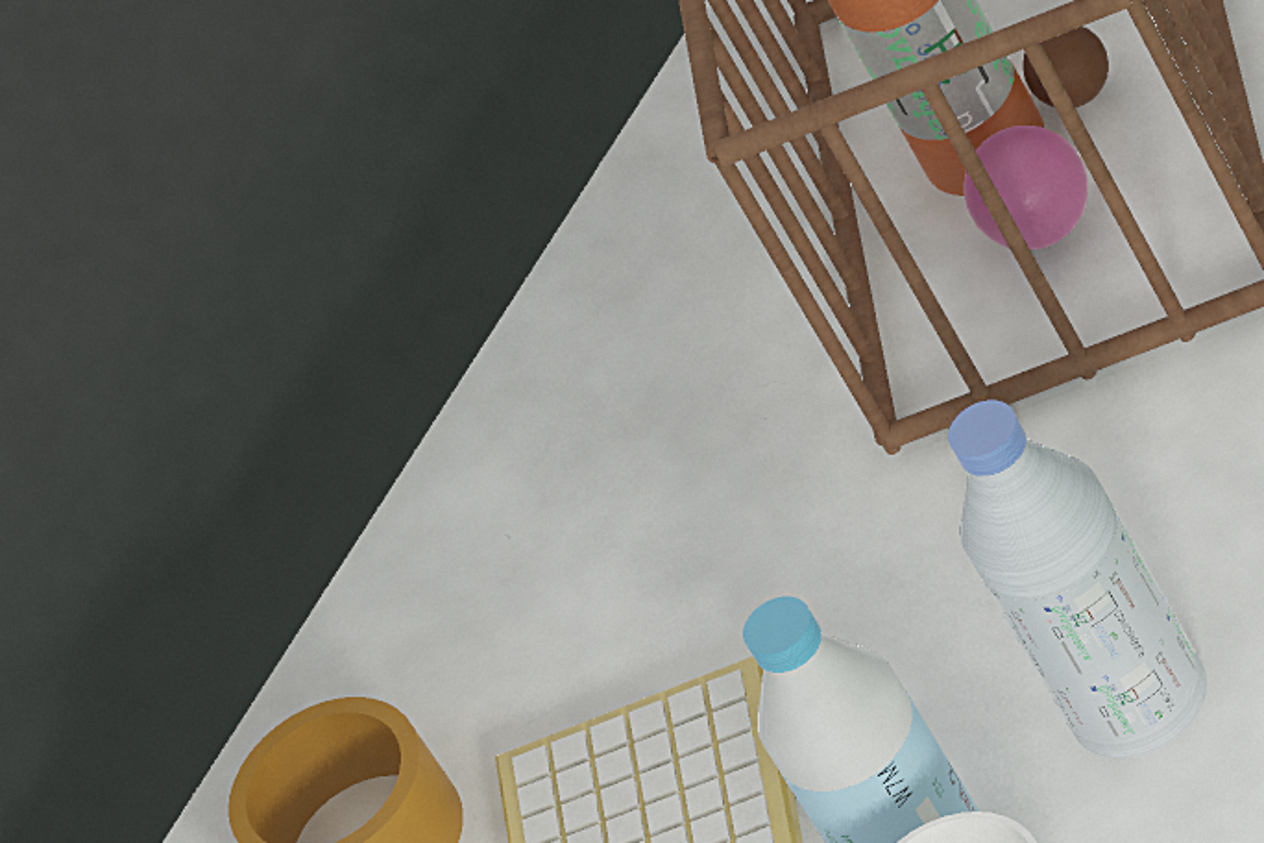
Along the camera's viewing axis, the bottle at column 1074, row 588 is 3.2 m out.
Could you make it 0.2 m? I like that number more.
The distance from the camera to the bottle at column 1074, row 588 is 3.2 m.
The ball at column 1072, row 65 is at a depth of 3.5 m.
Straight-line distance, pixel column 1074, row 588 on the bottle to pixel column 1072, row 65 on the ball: 0.4 m.
